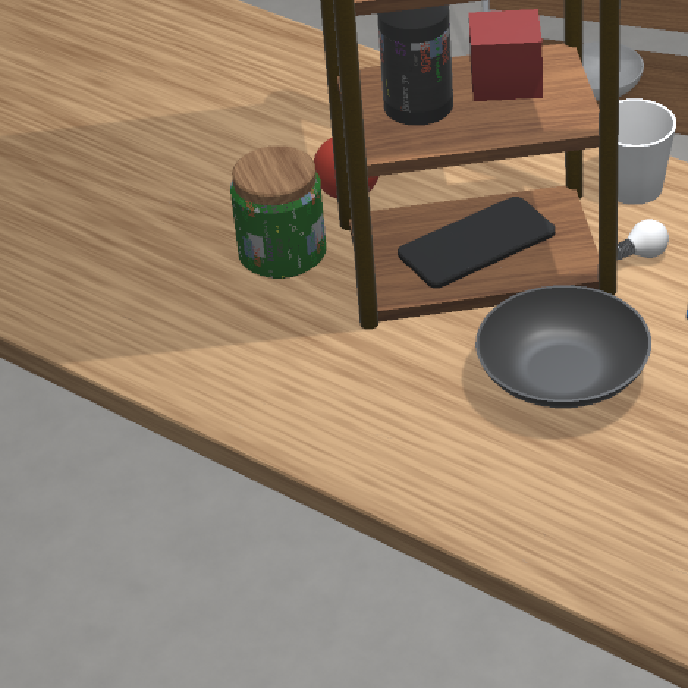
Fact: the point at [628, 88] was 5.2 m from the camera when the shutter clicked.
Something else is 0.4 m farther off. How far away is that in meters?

5.6 m

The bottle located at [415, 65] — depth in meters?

2.66 m

